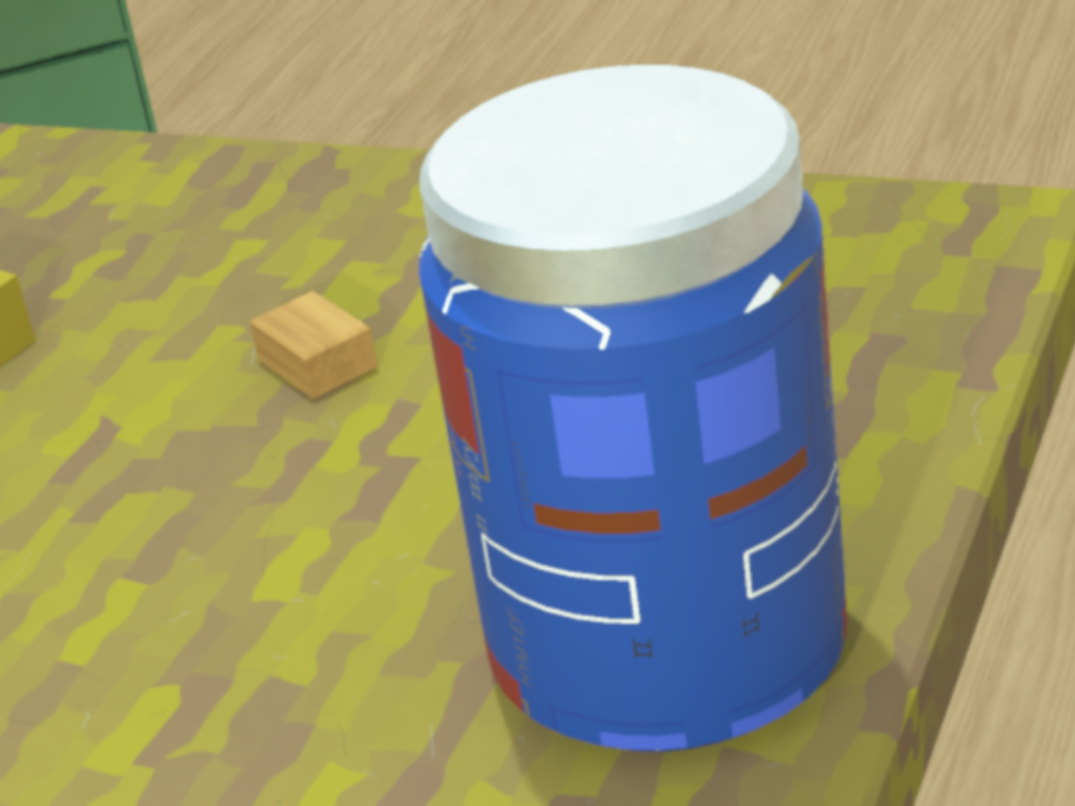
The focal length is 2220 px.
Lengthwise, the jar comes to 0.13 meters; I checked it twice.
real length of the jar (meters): 0.13
